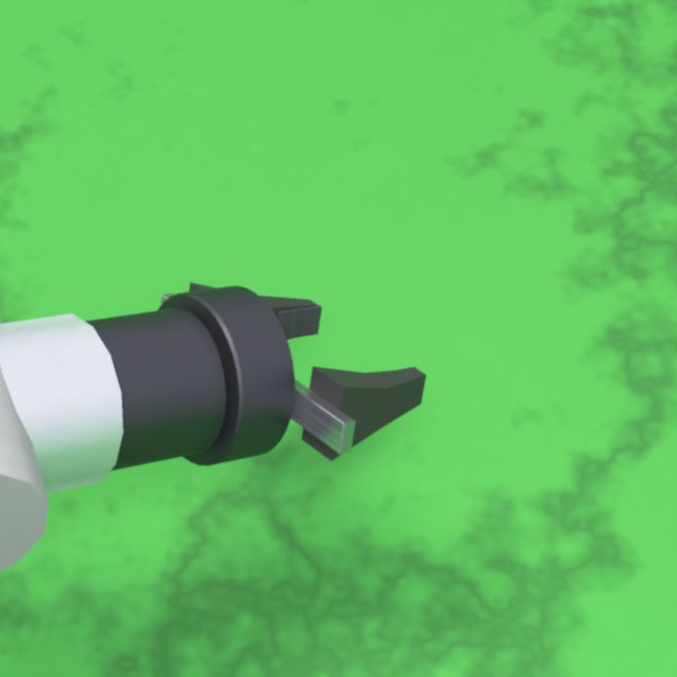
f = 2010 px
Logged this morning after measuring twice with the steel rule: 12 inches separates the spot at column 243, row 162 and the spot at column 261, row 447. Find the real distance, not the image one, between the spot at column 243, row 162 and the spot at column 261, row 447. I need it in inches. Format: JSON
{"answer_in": 12}
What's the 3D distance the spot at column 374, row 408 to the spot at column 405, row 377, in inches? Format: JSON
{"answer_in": 1.1}
